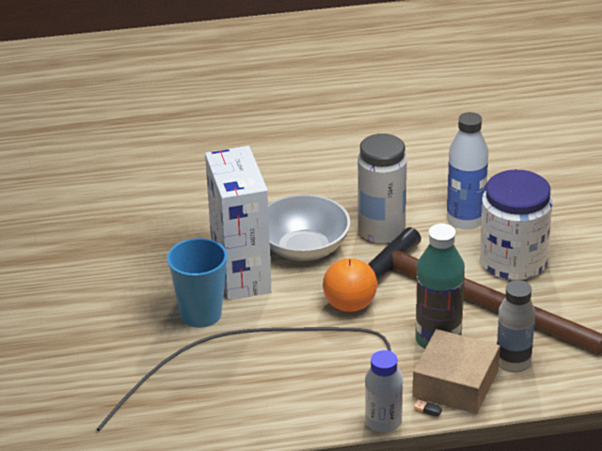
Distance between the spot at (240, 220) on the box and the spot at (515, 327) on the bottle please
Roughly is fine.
About 1 ft
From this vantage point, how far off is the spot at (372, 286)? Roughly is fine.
About 7 ft
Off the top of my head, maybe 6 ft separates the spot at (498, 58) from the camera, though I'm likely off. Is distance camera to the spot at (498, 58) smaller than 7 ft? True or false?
False
